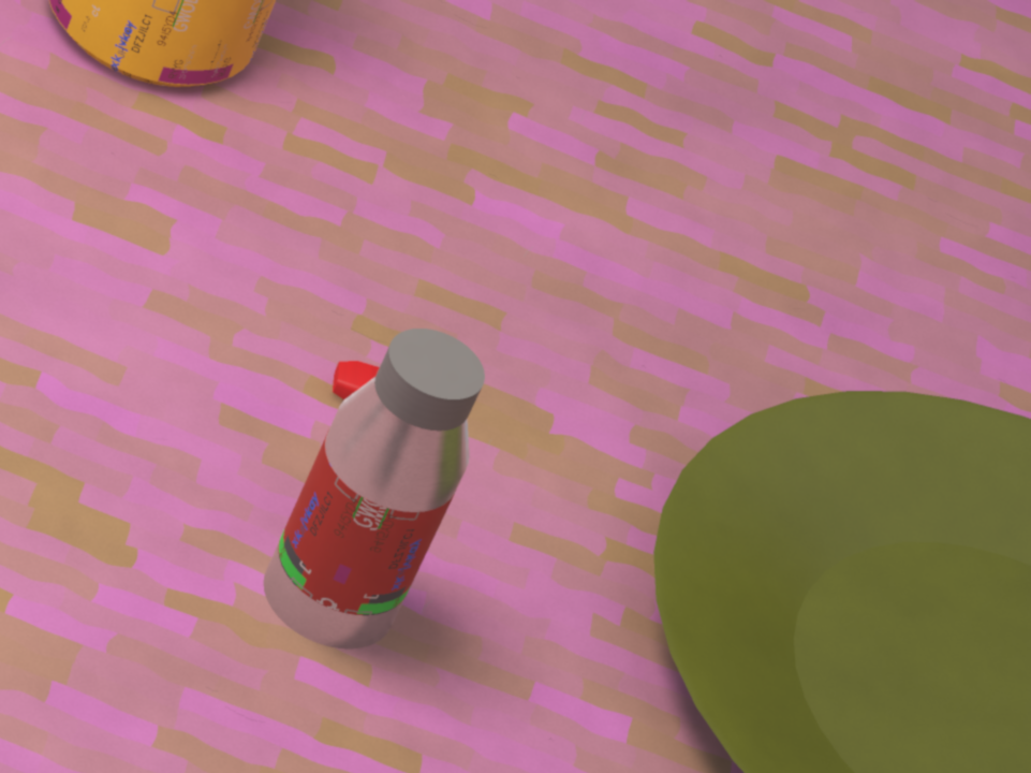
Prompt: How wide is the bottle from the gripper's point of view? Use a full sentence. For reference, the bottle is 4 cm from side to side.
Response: The span of the bottle from edge to edge is 4 cm.

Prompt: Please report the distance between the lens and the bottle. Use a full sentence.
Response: The z-distance from the camera to the bottle is 137 cm.

